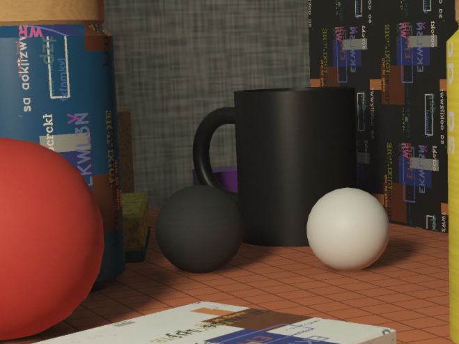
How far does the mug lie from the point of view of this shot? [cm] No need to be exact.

66 cm.

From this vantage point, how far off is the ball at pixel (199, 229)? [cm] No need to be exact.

57 cm.

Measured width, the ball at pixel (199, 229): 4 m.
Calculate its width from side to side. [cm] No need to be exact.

About 4 cm, going by the photo. Is 4 m a typo?

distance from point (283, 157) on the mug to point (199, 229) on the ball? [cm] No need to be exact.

10 cm.

